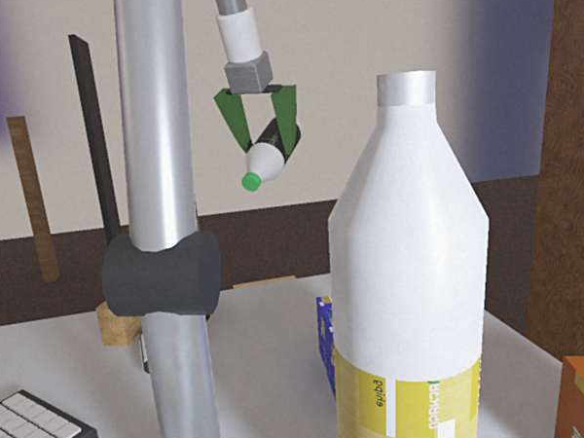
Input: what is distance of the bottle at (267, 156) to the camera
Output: approx. 73.6 cm
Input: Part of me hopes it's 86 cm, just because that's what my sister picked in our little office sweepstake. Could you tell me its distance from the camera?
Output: approx. 73.6 cm
